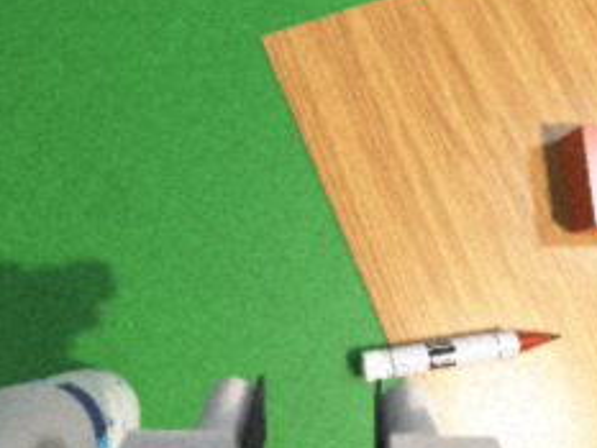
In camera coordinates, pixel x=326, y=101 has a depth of 39.8 cm.
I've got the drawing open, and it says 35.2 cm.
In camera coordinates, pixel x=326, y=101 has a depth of 35.2 cm.
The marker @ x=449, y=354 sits 31.9 cm from the camera.
